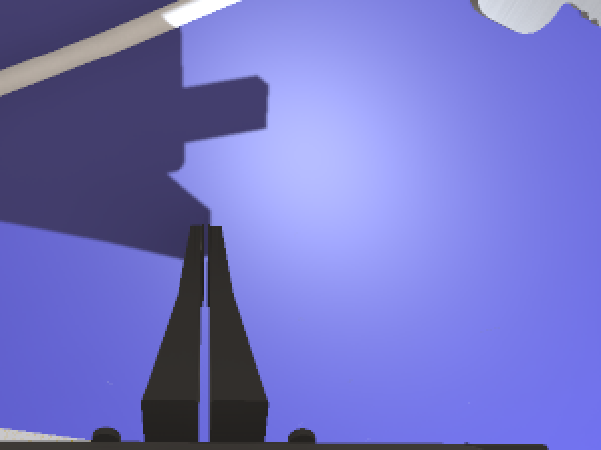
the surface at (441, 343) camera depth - 23 centimeters.
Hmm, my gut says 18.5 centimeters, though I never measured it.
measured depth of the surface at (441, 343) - 23 centimeters.
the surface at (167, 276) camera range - 16.7 centimeters.
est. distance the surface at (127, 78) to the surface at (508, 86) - 11 centimeters.
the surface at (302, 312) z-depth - 19.5 centimeters.
